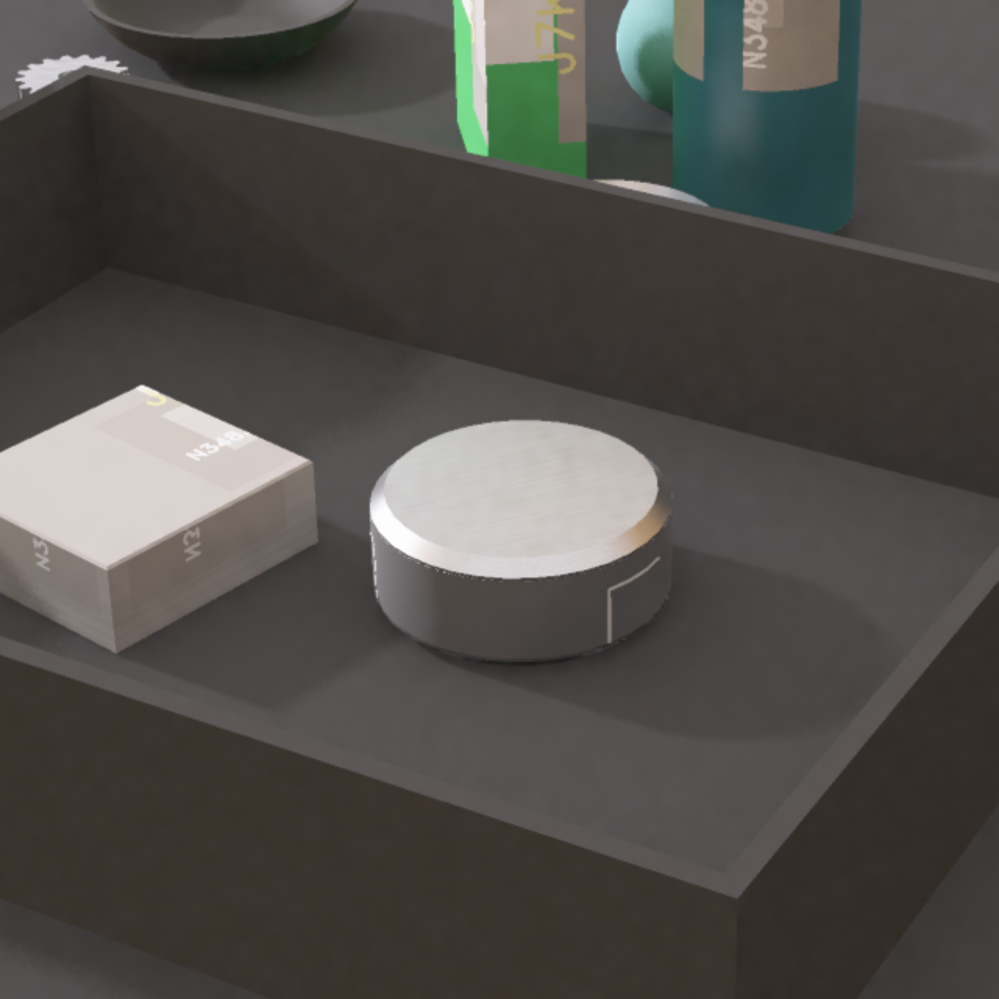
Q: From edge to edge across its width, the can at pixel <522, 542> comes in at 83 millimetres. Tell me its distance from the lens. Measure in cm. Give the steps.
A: True span = 8.3 cm (given)
Edges: (372, 543), (670, 543)
Apparent span = 670 − 372 = 298 px
Focal length ≈ 2900 px
Distance = focal length × true span ÷ apparent span = 2900 × 8.3 ÷ 298 = 80.8 cm
